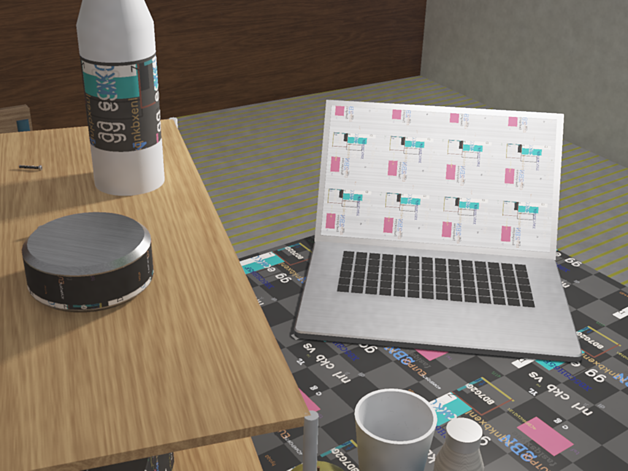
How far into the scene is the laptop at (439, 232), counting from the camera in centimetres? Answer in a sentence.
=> Measured from the camera, the laptop at (439, 232) is 120.7 centimeters away.
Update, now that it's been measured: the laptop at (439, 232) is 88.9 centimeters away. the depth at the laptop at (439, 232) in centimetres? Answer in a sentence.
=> The scene depth at the laptop at (439, 232) is 88.9 centimeters.
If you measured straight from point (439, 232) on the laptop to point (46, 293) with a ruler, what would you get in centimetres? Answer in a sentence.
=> The direct distance between point (439, 232) on the laptop and point (46, 293) works out to 56.7 centimeters.
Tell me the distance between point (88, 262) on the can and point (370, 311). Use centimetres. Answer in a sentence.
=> Going straight from point (88, 262) on the can to point (370, 311) covers 43 centimeters.
